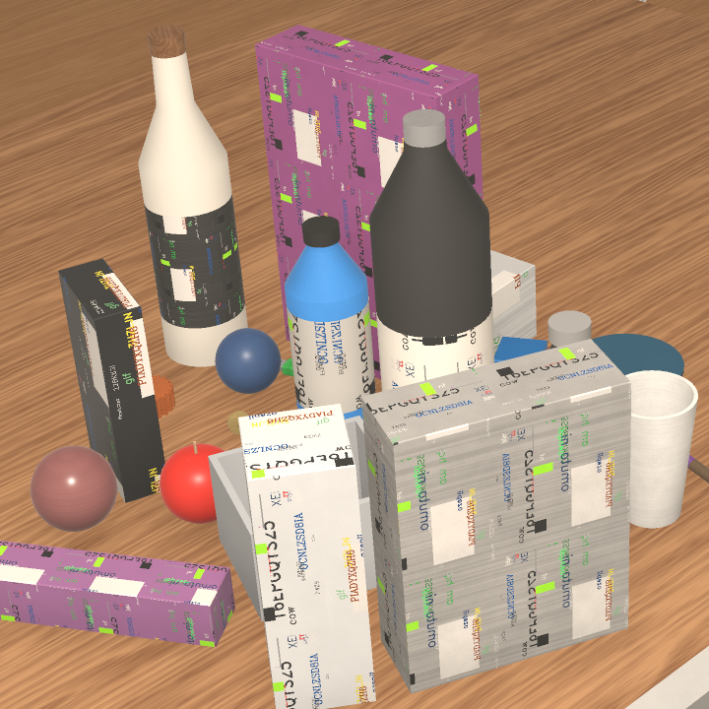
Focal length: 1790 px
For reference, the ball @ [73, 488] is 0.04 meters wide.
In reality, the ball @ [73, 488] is 0.04 meters wide.
